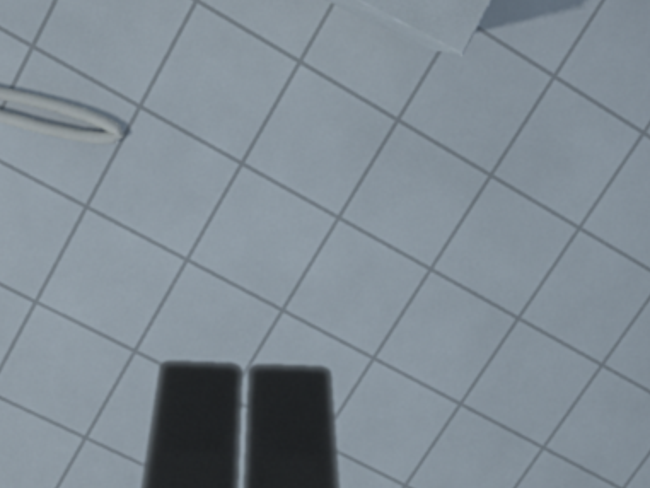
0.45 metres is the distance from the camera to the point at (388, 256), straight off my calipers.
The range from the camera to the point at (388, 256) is 0.45 metres.
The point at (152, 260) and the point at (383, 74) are 0.143 metres apart.
